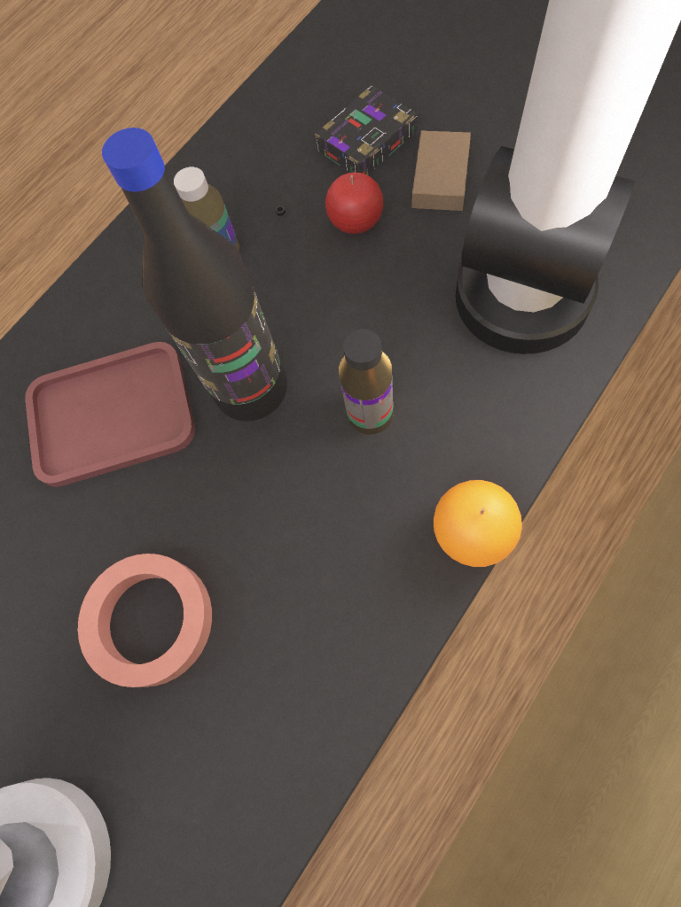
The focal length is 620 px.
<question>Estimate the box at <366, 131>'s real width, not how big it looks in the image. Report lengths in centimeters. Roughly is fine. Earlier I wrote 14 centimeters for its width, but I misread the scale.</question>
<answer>10 centimeters</answer>
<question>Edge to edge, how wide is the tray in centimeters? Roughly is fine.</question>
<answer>16 centimeters</answer>
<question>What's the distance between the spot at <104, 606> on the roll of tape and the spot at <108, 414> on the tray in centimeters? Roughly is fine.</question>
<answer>19 centimeters</answer>
